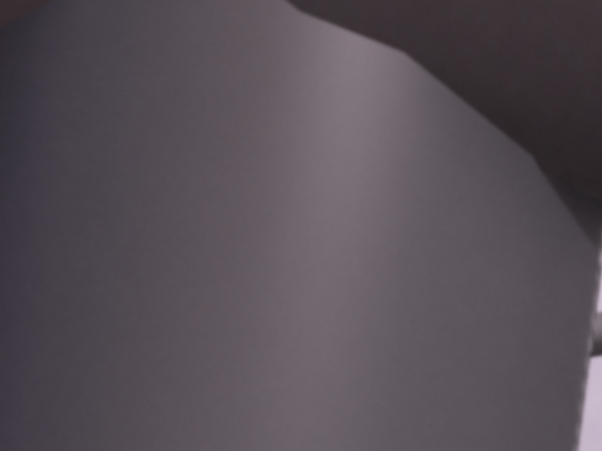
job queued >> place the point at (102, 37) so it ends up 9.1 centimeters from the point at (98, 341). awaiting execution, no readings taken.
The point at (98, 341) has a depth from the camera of 22 centimeters.
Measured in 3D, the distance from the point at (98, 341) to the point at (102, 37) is 3 centimeters.
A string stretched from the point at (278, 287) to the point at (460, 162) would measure 2.2 centimeters.
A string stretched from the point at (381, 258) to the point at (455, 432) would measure 2 centimeters.
